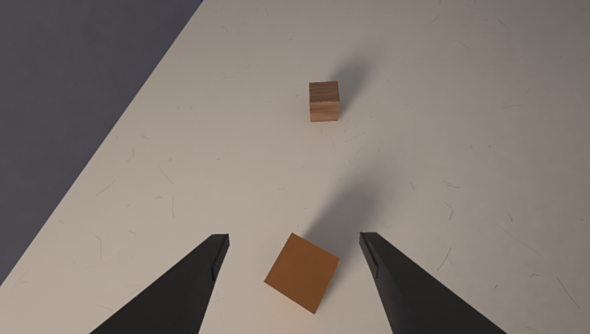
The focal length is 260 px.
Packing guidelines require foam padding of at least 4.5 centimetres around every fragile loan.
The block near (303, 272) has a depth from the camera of 18.7 centimetres.
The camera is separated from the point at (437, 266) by 21.8 centimetres.
